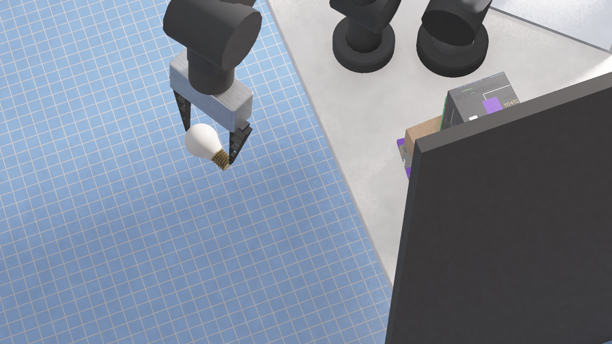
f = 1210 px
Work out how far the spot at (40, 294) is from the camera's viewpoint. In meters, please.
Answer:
about 2.94 meters
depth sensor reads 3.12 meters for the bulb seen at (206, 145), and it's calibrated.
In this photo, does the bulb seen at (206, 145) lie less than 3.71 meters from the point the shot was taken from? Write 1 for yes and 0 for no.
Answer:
1
